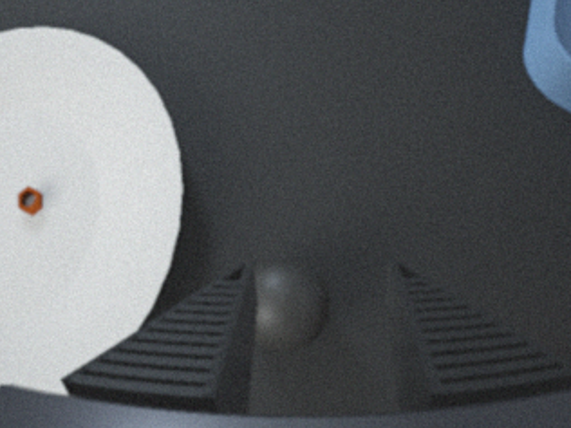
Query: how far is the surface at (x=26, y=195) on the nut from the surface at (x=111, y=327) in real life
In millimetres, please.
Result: Just about 86 millimeters.
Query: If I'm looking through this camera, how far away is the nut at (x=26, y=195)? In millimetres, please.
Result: Depth: 219 millimeters.
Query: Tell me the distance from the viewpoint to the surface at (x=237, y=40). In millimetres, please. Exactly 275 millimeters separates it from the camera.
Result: The stated value is 275 millimeters.
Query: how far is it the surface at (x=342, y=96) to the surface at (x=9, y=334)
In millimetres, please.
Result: Straight line: 225 millimeters.
